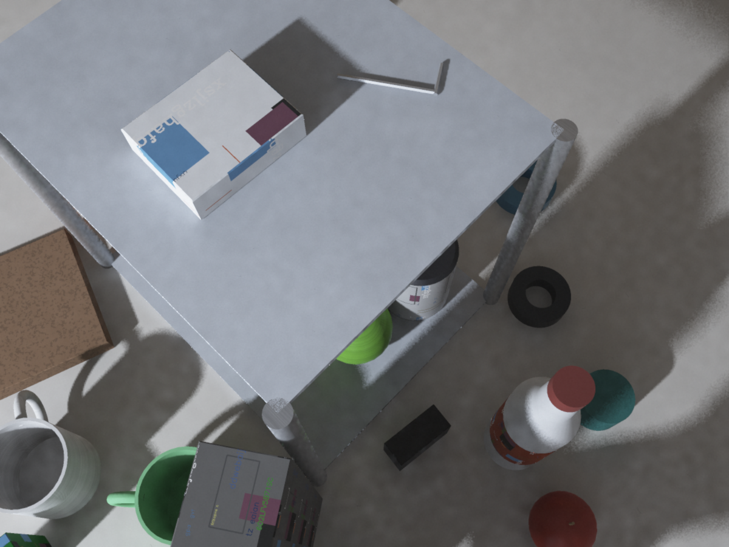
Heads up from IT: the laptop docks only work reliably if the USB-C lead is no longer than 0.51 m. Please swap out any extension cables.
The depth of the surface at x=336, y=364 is 0.739 m.
